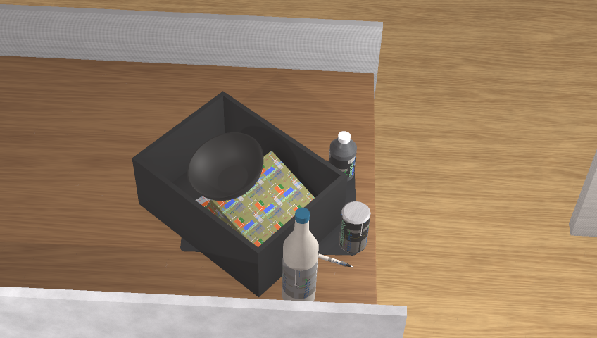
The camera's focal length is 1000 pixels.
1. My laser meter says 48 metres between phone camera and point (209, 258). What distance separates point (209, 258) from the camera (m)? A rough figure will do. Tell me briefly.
That 48 metres doesn't fit this picture. I'd estimate 2.3 metres.
